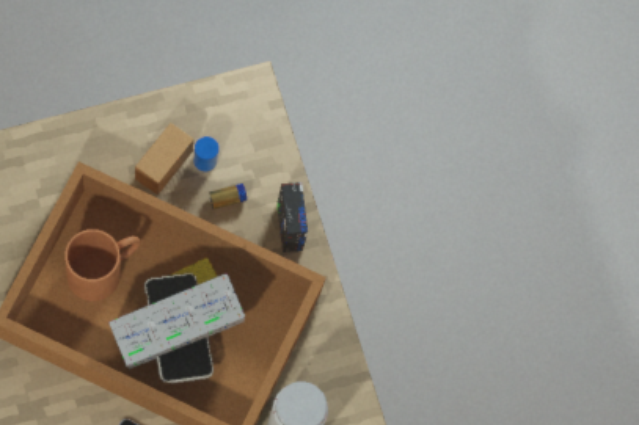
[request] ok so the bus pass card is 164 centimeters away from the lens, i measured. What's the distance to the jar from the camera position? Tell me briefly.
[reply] Looks like 261 centimeters.
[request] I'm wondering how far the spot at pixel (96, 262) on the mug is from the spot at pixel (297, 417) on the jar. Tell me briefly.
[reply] Somewhere around 39 centimeters.
